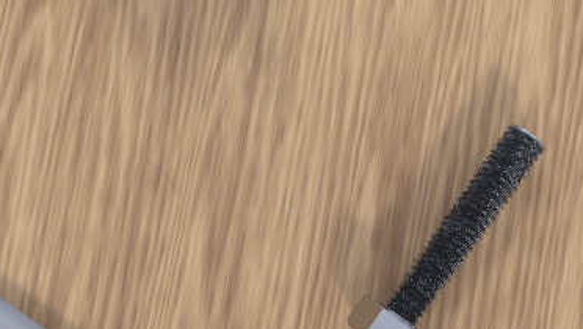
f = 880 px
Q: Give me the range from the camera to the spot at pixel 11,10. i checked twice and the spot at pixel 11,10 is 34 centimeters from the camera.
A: It's 34 centimeters away.
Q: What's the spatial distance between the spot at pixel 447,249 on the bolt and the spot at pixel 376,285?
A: 3.3 centimeters
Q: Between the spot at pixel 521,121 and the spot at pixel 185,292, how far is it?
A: I get 14 centimeters.
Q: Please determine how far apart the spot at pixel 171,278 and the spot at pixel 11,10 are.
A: It comes to 11.7 centimeters.
